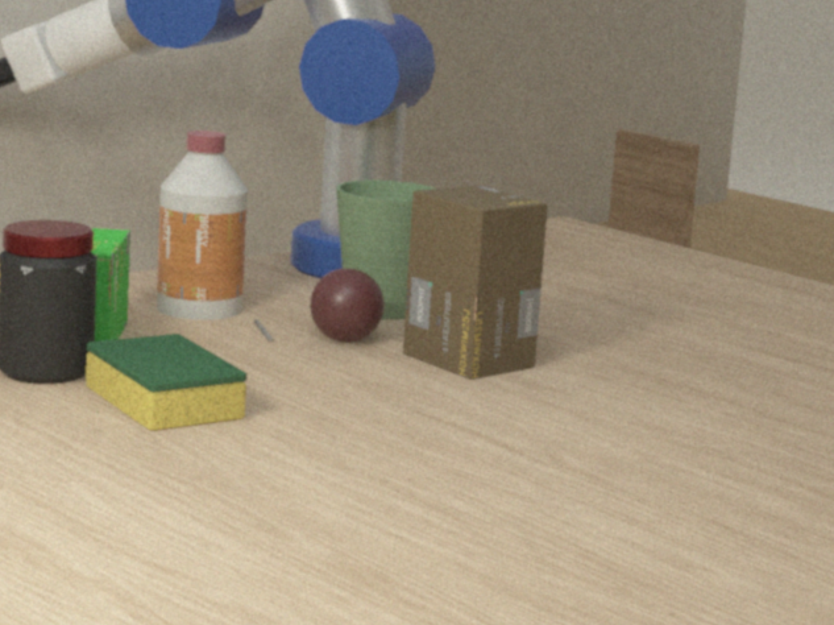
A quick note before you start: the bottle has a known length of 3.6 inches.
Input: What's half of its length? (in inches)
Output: 1.8 inches
